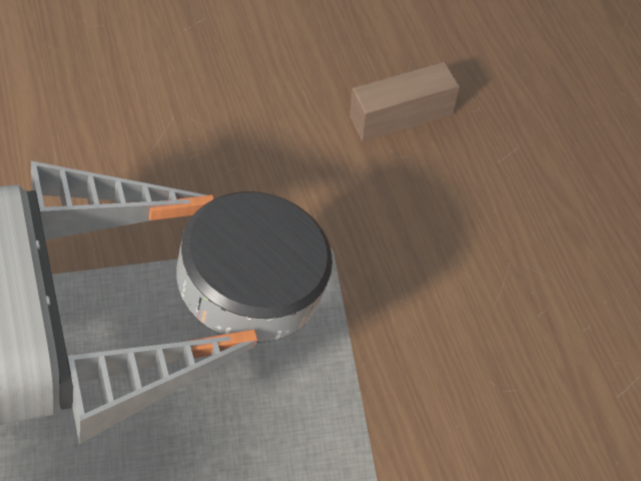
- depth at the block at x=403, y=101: 682 mm
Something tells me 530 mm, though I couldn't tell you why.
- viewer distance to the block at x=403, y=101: 682 mm
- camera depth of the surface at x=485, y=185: 689 mm
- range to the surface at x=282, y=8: 775 mm
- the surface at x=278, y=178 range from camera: 687 mm
